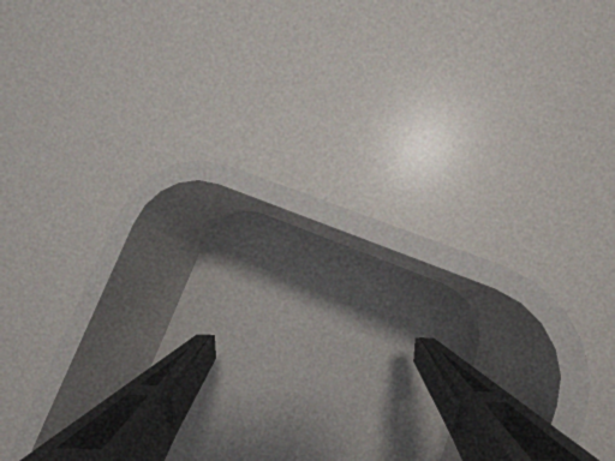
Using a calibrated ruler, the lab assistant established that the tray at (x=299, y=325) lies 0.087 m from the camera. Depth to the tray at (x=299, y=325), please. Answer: 0.087 m
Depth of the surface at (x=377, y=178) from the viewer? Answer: ~0.092 m
